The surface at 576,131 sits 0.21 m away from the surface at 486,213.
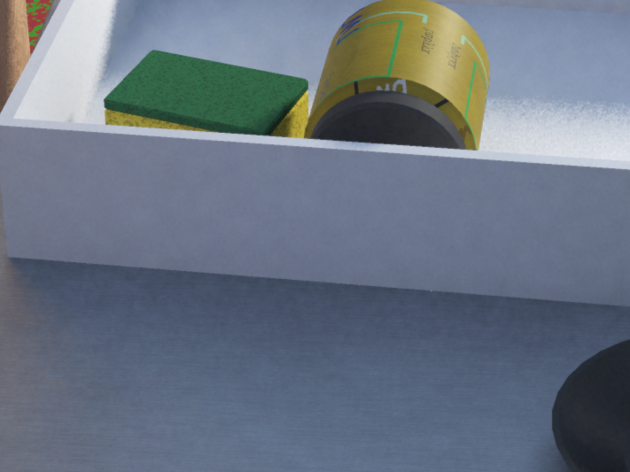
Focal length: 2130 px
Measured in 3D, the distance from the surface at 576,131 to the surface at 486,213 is 0.21 m.
